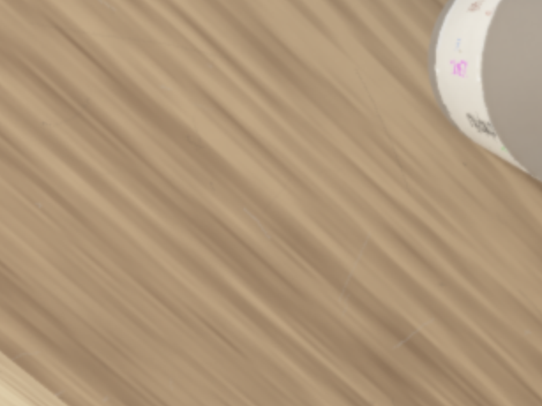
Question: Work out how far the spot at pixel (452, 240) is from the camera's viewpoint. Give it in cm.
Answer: About 24.5 centimetres

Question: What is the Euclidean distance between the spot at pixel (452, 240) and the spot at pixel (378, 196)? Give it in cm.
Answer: About 2.6 centimetres

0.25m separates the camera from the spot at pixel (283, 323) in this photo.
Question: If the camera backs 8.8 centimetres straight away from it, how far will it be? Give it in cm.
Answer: 33.8 centimetres

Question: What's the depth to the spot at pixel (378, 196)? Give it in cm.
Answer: About 24.2 centimetres

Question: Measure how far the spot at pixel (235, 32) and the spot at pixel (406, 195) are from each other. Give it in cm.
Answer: About 6.7 centimetres

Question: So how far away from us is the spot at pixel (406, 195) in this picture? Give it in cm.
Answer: About 24.1 centimetres

